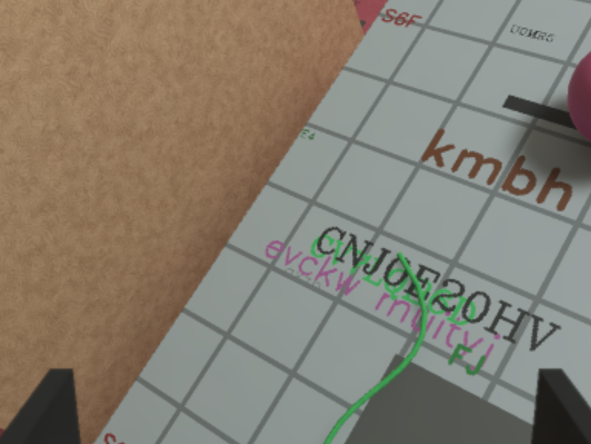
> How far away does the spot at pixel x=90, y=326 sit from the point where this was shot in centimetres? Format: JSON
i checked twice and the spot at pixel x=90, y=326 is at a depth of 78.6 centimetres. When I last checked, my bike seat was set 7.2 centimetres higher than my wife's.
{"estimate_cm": 78.6}
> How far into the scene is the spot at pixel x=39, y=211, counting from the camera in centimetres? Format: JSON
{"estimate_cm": 67}
